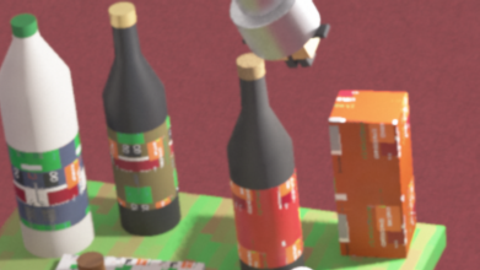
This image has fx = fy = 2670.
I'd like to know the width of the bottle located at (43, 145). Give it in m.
0.09 m
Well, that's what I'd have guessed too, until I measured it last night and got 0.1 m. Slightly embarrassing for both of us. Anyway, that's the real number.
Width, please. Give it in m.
0.1 m
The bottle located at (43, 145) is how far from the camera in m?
3.67 m
